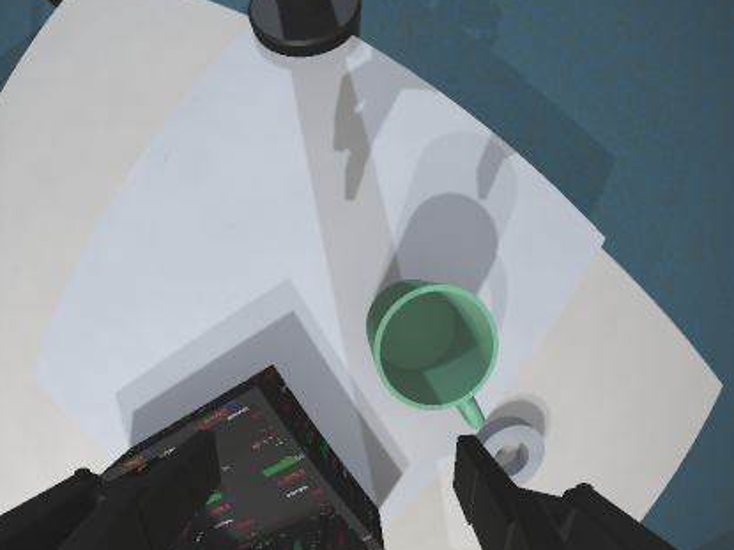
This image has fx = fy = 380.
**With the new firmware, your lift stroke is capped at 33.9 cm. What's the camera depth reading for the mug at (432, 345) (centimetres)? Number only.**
26.3

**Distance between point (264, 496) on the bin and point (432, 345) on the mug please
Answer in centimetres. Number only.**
18.2

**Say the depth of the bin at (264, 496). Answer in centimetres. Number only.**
26

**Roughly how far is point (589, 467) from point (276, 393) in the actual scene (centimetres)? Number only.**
29.5

